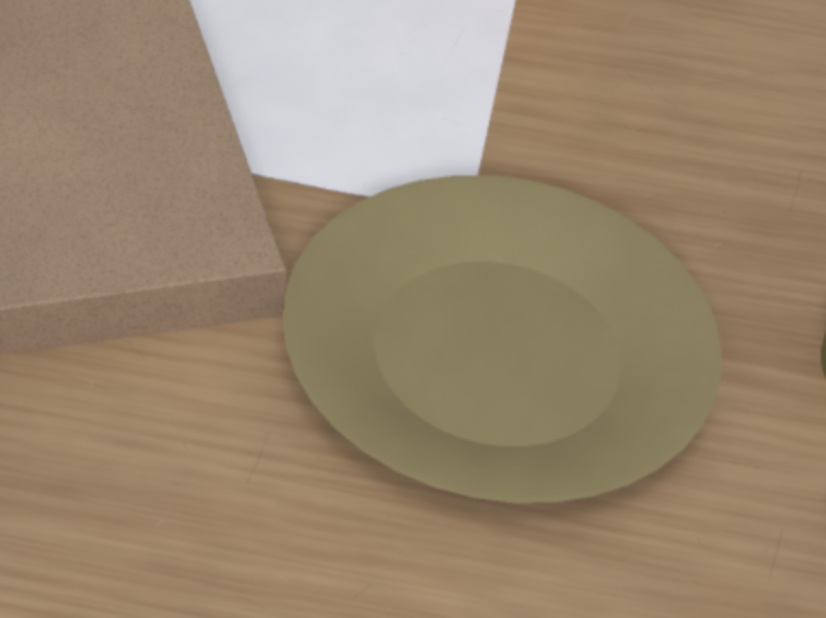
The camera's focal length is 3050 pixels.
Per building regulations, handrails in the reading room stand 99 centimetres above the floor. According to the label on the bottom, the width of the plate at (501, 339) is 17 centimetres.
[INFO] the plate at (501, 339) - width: 17 centimetres
